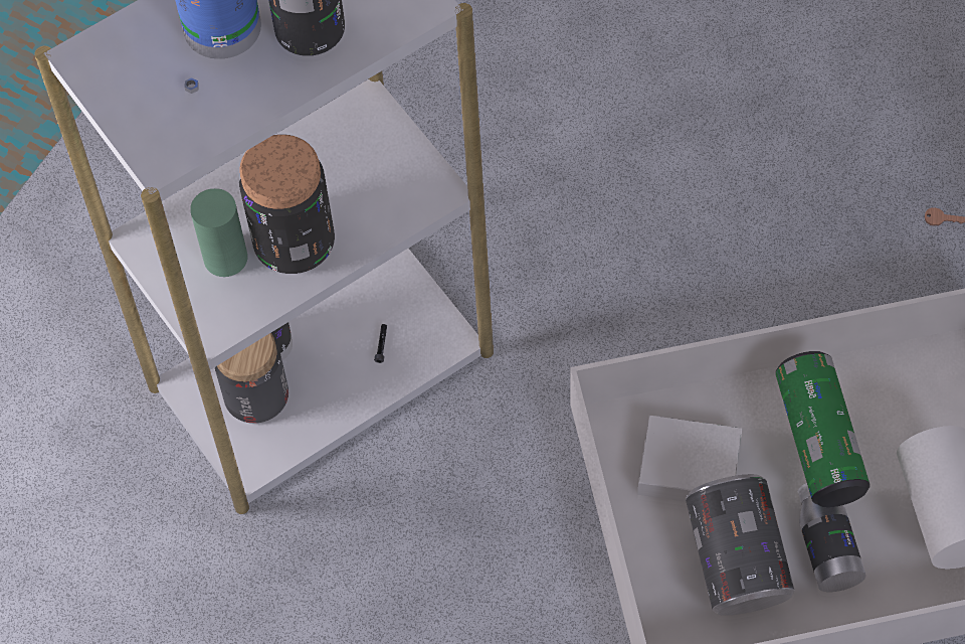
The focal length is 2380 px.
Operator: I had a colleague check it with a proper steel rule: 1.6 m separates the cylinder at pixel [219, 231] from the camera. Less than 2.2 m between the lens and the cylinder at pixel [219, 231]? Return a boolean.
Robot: true
